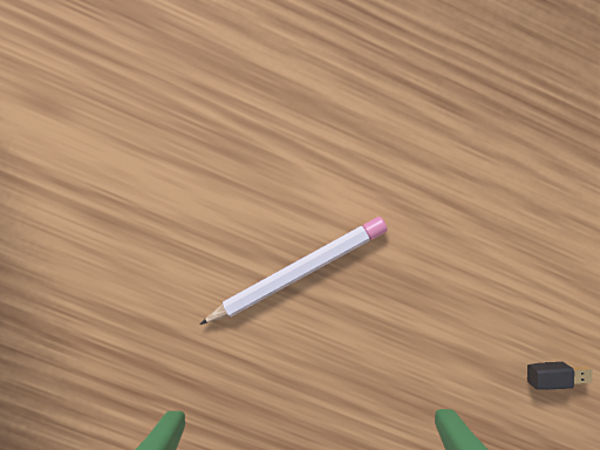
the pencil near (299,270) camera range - 26.9 centimeters
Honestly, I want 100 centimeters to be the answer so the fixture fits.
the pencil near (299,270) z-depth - 26.9 centimeters
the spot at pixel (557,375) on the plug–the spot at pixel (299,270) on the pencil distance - 15.6 centimeters
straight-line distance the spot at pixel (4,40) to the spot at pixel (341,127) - 18 centimeters
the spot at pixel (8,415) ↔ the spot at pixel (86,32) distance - 21.2 centimeters
